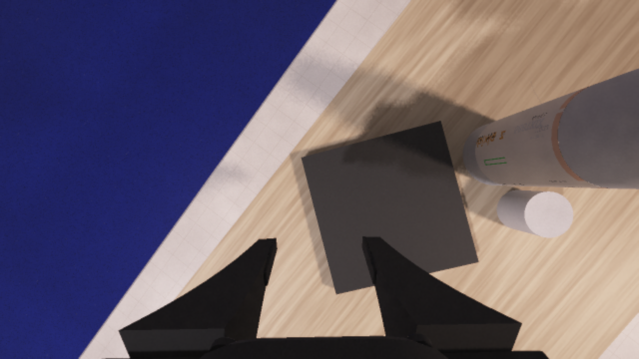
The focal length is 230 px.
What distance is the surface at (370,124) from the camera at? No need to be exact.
~7 inches

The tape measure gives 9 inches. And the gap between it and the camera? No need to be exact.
9 inches

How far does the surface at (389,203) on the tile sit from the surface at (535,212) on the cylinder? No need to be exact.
~4 inches

